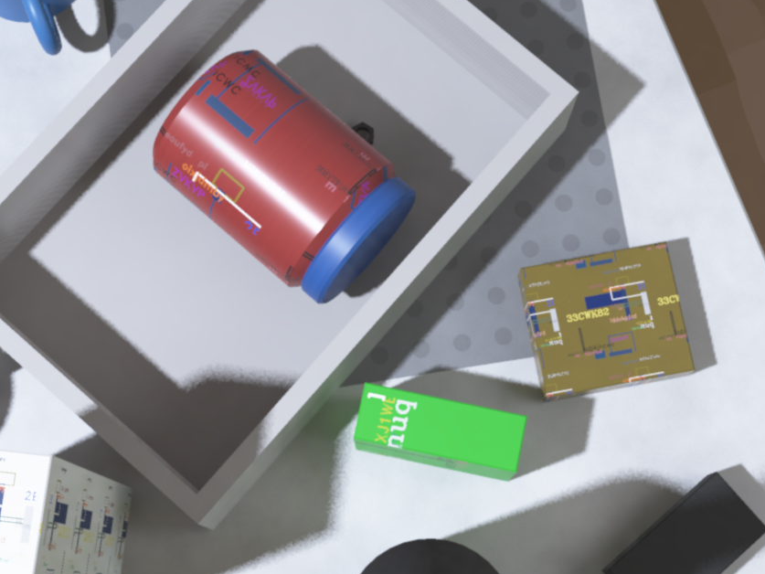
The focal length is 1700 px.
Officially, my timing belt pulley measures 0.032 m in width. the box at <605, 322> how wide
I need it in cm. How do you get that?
Depth ≈ 92.7 cm
Endpoints: (529, 336), (680, 307)
Apparent span = sqrt((680 - 529)^2 + (336 - 307)^2) = 154 px
Real span = depth * apparent span / focal length = 92.7 * 154 / 1700 = 8.4 cm
